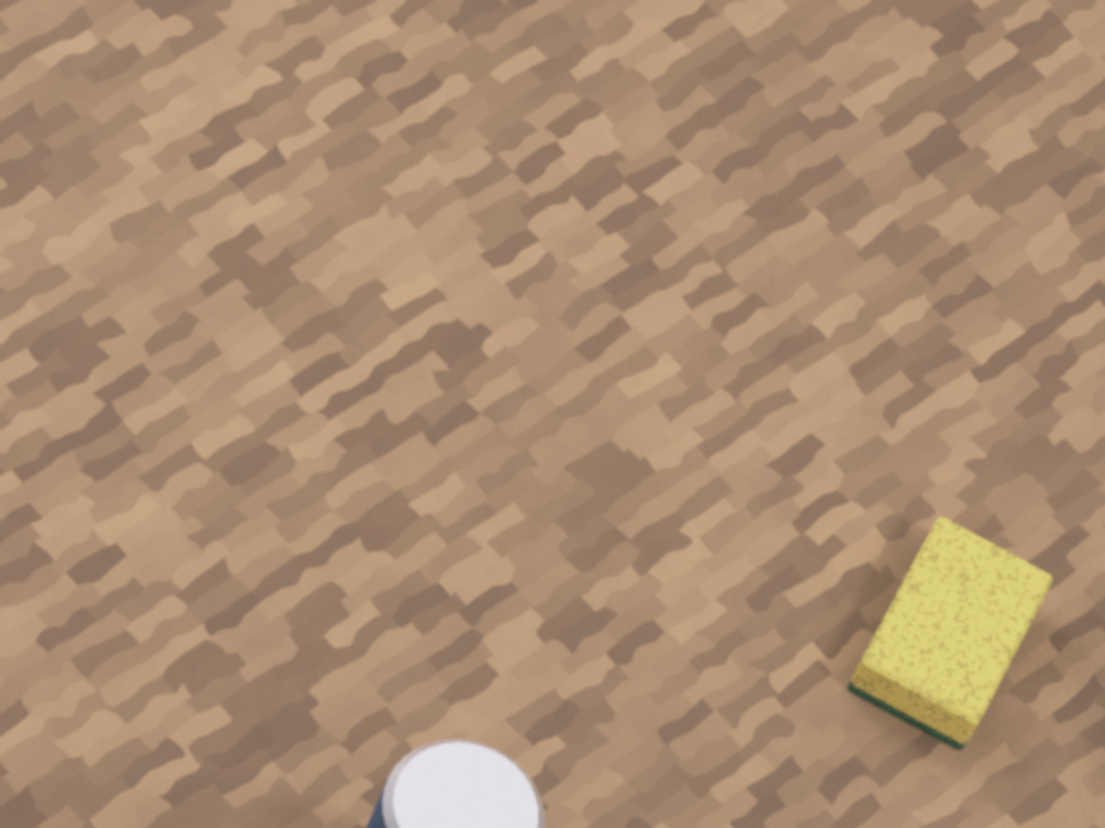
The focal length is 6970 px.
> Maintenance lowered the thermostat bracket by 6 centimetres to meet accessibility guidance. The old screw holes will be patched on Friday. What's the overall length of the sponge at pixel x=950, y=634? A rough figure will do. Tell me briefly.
The longest visible dimension of the sponge at pixel x=950, y=634 is 10 centimetres.
